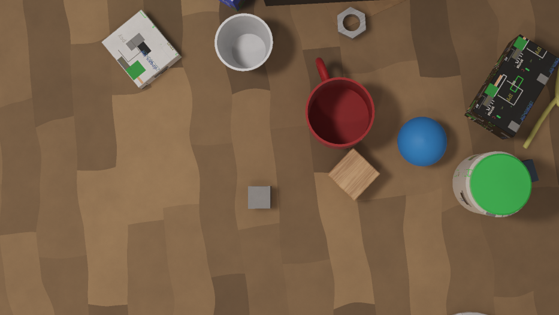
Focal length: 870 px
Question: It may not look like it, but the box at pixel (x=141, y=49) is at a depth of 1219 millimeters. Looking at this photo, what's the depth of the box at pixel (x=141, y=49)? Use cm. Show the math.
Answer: Distance from the camera = 121.9 cm (your figure)
There's nothing to calculate: the depth is 121.9 cm.
